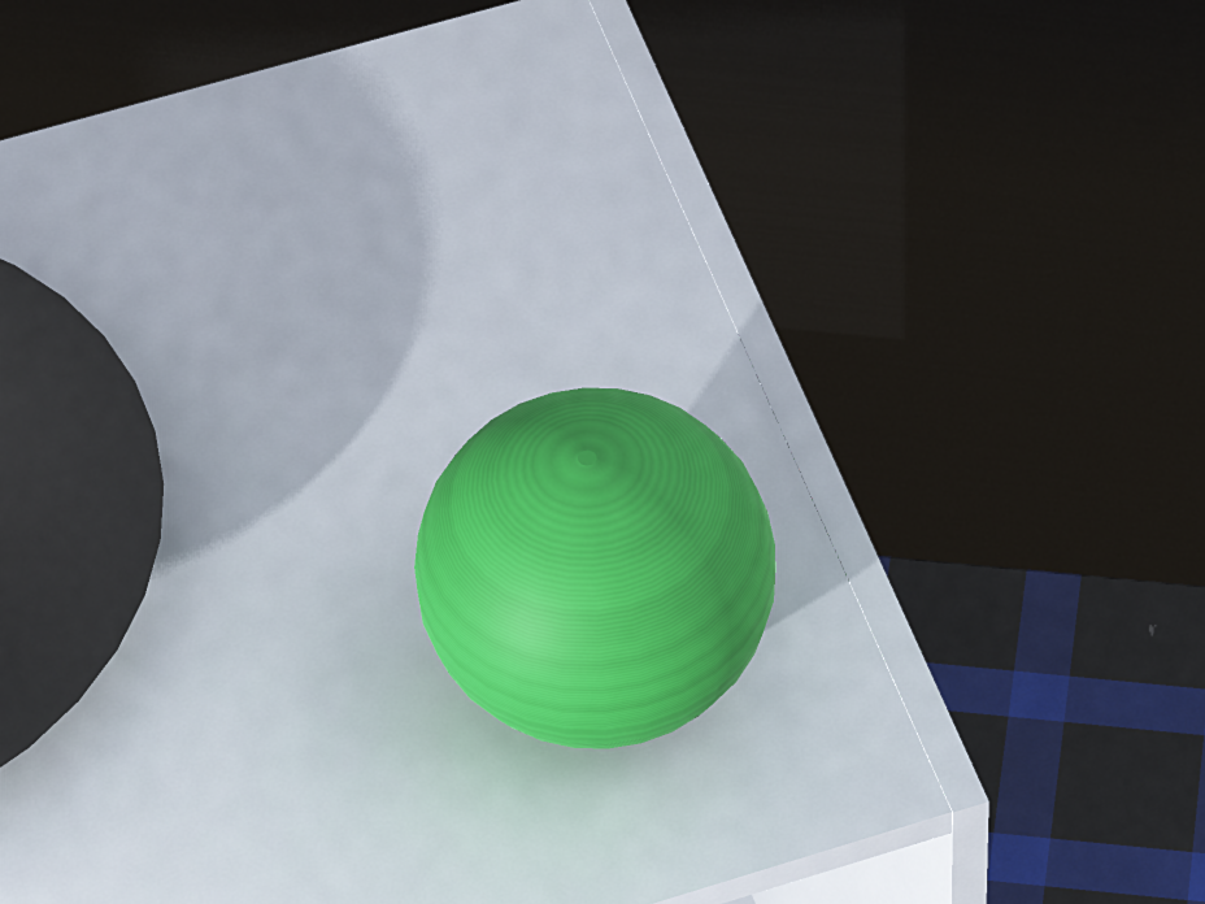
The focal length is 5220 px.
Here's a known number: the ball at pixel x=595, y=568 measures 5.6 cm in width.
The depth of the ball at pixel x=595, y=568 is 79.5 cm.
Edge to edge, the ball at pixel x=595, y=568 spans 5.6 cm.
